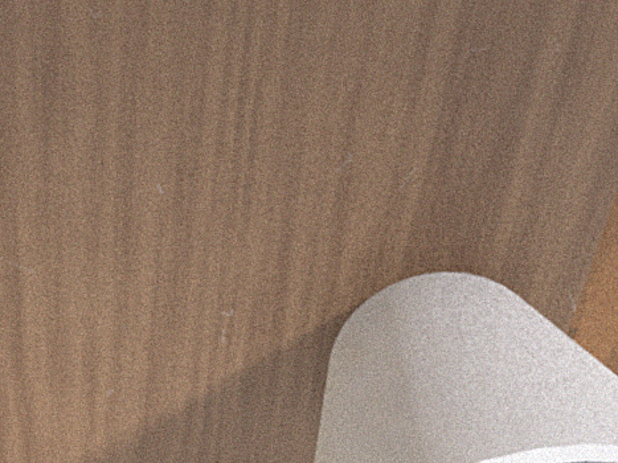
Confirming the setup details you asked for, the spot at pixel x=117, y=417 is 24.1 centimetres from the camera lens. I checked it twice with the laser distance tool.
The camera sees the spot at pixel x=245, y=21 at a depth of 19.1 centimetres.
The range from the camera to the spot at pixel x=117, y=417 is 24.1 centimetres.
